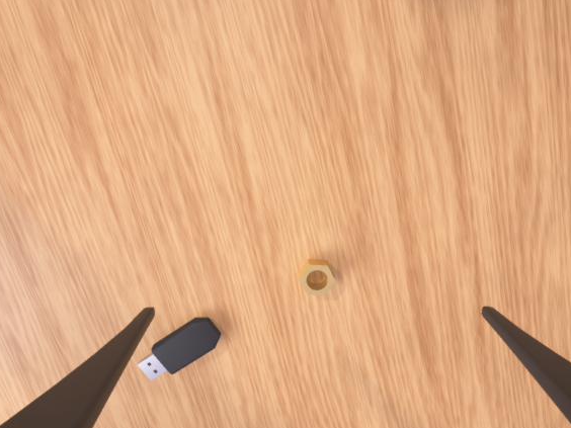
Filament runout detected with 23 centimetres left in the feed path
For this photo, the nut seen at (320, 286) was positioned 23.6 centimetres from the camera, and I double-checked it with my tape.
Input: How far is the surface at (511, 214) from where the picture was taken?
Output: The depth is 23.1 centimetres.
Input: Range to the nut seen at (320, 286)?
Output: Based on your figure, 23.6 centimetres.
